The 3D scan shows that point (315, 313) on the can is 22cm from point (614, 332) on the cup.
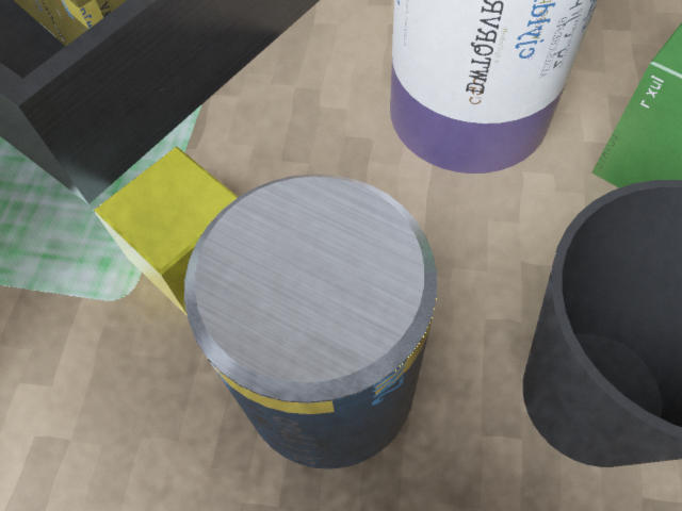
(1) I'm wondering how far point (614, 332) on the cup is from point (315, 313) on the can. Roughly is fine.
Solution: The direct distance between point (315, 313) on the can and point (614, 332) on the cup works out to 22cm.
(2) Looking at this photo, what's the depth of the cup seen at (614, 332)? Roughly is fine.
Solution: The range from the camera to the cup seen at (614, 332) is 37cm.
